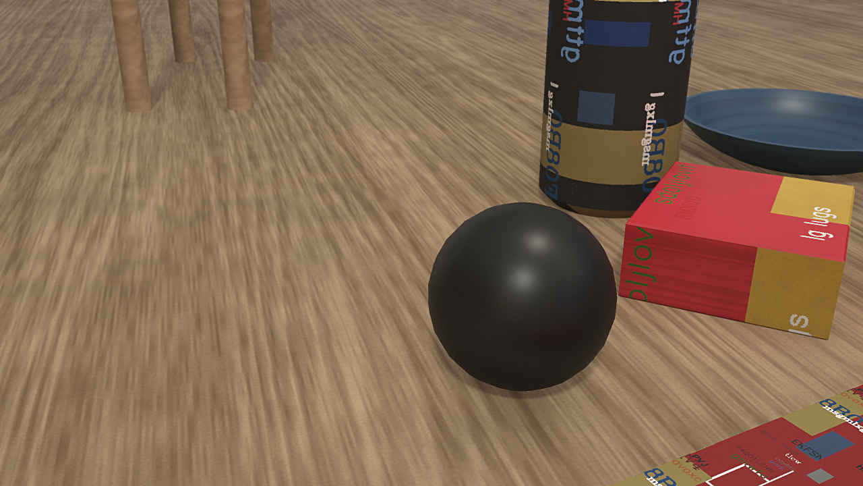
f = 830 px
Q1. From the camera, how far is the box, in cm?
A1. 28.7 cm

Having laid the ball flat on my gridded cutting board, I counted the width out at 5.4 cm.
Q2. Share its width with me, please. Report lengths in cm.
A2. 5.4 cm

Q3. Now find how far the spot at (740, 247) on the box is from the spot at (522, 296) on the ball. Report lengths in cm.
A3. 10.4 cm

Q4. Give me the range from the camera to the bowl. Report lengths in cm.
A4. 51.3 cm

